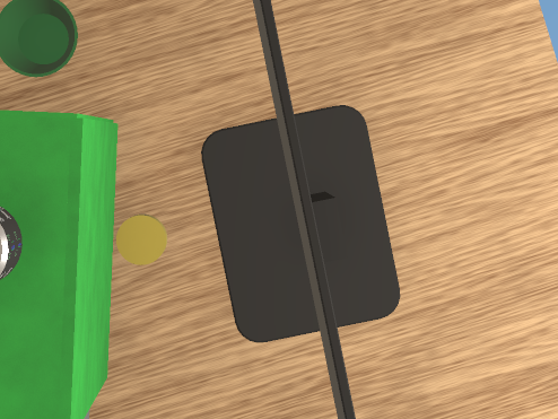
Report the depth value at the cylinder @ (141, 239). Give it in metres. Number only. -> 2.39
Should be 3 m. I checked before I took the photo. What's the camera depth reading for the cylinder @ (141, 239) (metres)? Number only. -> 3
